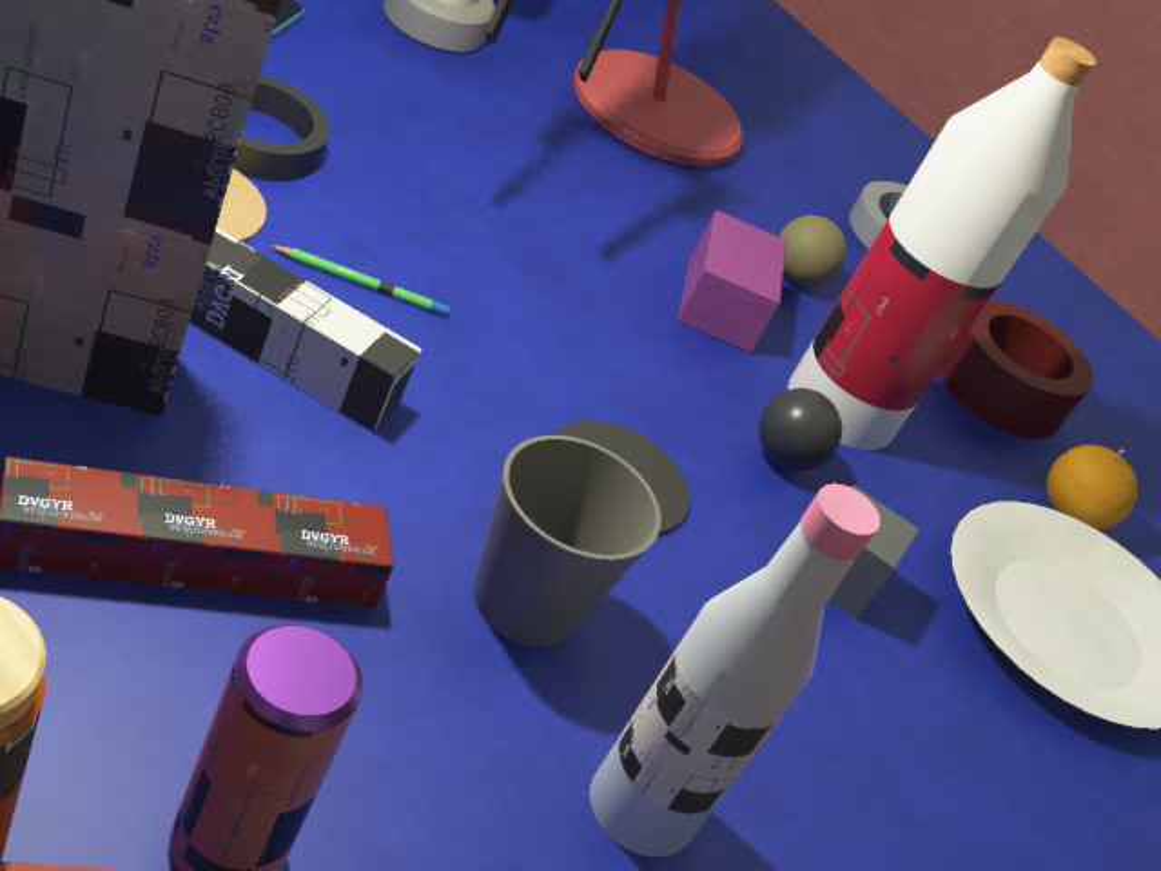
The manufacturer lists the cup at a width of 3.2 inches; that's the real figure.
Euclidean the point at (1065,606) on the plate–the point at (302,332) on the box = 21.7 inches
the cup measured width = 3.2 inches
